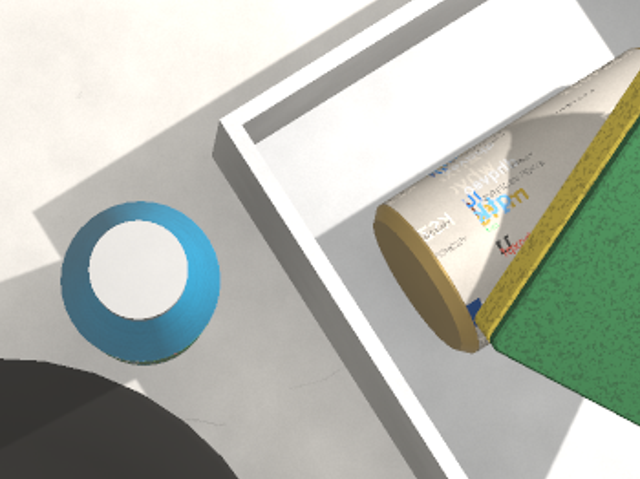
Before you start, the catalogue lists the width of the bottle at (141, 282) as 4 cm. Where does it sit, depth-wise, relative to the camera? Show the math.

Physical span ≈ 4.0 cm (given)
Opposite edges: (84, 224), (196, 337)
Span in pixels = sqrt((196 - 84)^2 + (337 - 224)^2) = 159 px
Focal length ≈ 1350 px
Depth = focal length * physical span / span in pixels = 1350 * 4.0 / 159 = 34.0 cm
